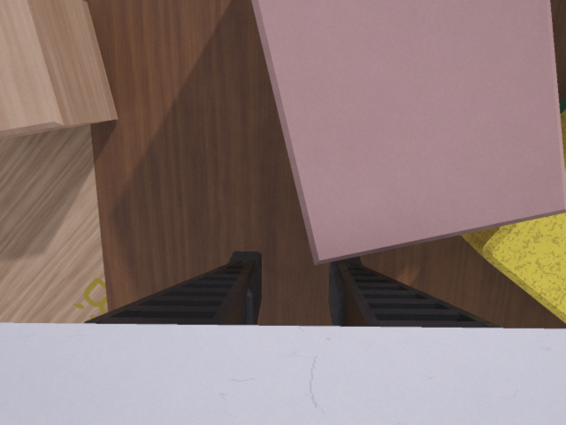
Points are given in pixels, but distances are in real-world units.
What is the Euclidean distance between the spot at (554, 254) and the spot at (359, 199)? 7 cm
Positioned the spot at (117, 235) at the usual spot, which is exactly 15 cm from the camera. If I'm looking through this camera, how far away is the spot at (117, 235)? 15 cm
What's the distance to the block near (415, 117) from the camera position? 7.9 cm
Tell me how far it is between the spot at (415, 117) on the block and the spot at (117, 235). 10.7 cm
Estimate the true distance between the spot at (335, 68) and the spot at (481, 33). 2.5 cm
